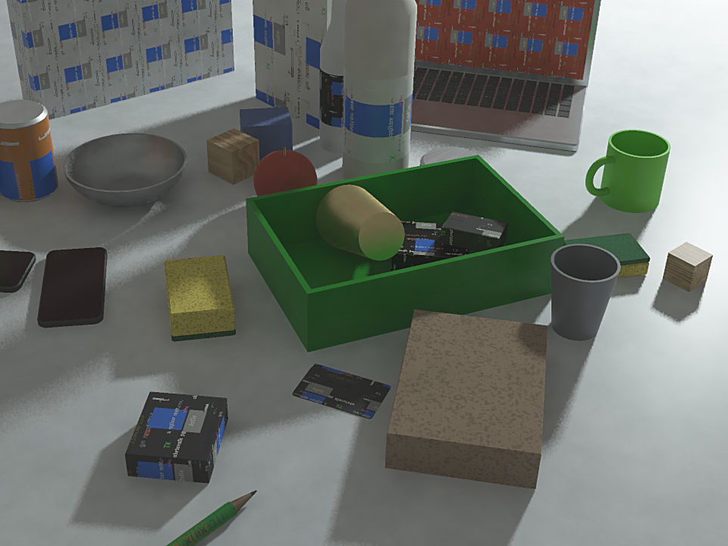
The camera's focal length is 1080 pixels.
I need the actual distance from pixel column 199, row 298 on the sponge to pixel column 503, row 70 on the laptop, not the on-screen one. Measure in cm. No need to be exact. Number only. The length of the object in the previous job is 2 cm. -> 75
